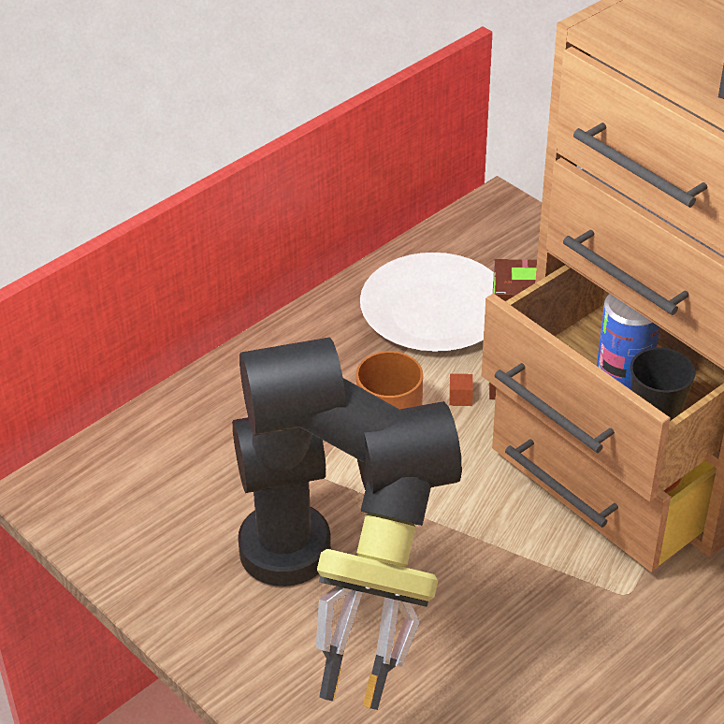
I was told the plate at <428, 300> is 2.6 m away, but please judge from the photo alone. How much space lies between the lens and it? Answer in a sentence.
The distance from the camera to the plate at <428, 300> is 2.3 m.
